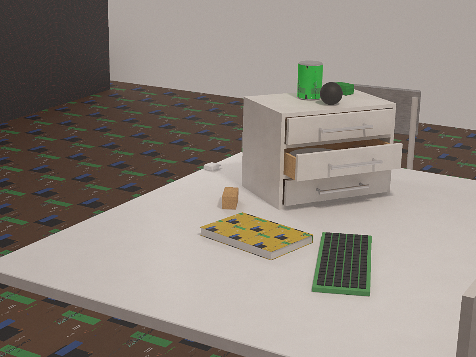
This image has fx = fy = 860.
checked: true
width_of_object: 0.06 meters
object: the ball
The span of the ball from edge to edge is 0.06 meters.
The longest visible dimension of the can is 0.11 meters.
